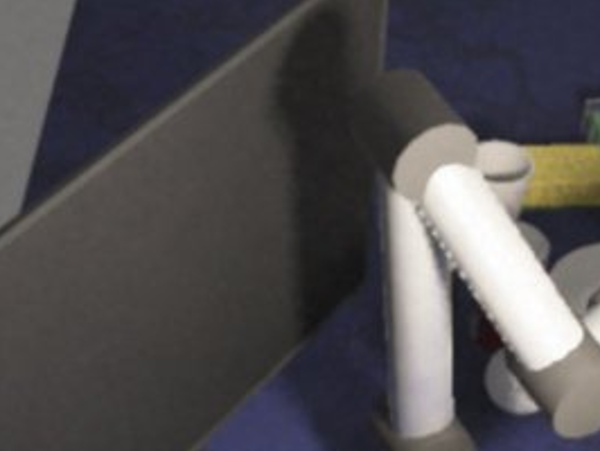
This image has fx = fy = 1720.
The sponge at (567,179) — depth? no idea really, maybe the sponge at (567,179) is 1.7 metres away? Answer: 1.83 metres.
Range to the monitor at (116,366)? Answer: 1.27 metres.
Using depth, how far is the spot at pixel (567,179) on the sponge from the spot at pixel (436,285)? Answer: 0.57 metres.
